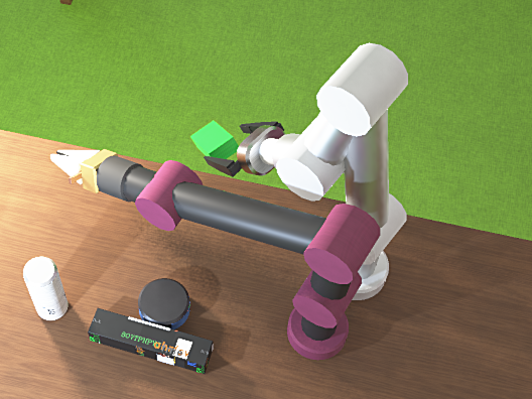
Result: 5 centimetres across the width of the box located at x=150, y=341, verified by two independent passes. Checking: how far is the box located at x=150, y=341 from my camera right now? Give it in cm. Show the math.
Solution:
Actual span = 5.0 cm (your figure)
Edge pixels: (145, 356), (154, 325)
Apparent span = √((154 − 145)² + (356 − 325)²) = 32 px
Focal length ≈ 920 px
Distance from the camera = focal length × actual span ÷ apparent span = 920 × 5.0 ÷ 32 = 143.8 cm
